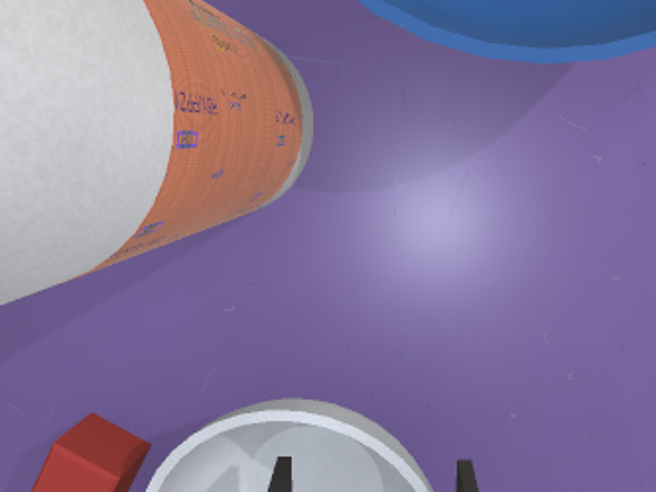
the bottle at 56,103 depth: 2.5 inches
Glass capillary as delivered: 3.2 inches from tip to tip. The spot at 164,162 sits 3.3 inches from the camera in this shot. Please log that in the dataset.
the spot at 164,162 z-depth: 3.3 inches
